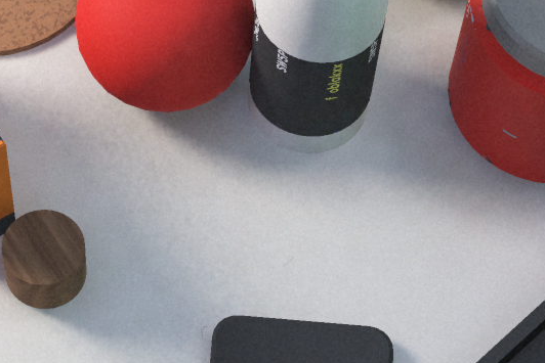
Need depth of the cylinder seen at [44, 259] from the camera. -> 82.5 cm
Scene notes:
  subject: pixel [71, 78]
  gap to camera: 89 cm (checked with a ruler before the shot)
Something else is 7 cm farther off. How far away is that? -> 96 cm
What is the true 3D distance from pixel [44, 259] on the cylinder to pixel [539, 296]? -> 19.9 cm
